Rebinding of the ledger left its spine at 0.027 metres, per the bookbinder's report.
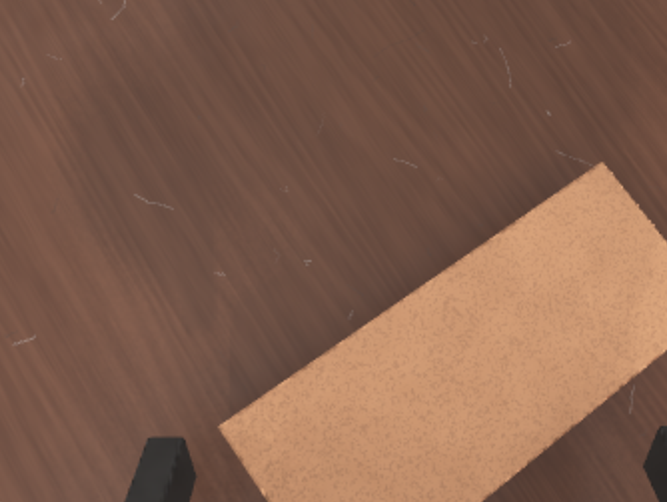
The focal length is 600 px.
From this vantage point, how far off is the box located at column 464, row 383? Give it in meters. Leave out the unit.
0.147
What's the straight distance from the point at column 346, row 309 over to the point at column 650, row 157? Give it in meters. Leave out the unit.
0.113
